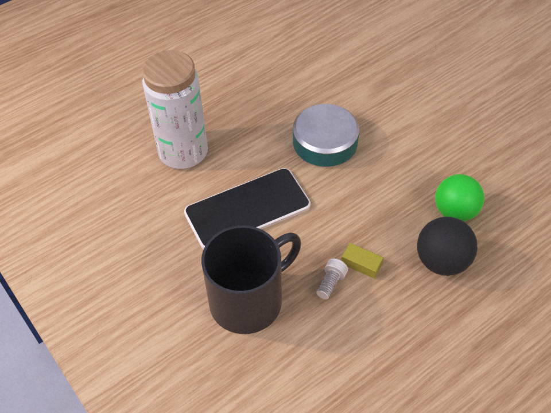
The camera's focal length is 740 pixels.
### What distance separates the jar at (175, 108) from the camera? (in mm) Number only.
853

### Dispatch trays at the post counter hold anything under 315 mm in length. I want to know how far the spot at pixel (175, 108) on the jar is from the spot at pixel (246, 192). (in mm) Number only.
139

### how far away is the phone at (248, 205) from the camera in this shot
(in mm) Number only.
904

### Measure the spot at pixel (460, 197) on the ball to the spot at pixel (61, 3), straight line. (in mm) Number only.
689

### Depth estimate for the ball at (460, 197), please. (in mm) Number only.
853

